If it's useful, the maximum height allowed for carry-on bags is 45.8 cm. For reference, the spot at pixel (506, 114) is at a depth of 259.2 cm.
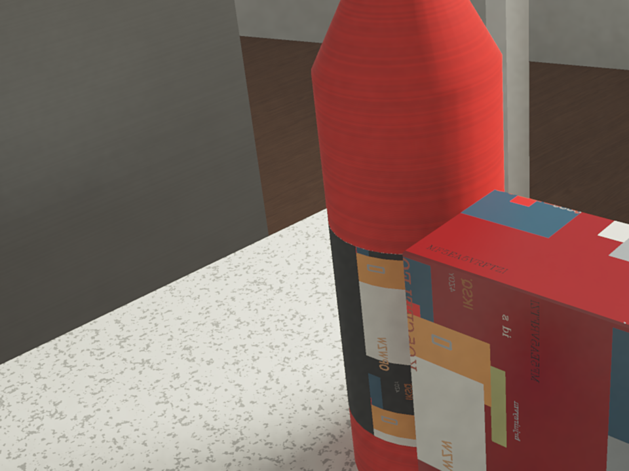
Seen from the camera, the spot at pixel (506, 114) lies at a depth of 259.2 cm.
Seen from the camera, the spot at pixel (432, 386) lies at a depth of 42.7 cm.
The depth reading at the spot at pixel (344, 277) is 51.6 cm.
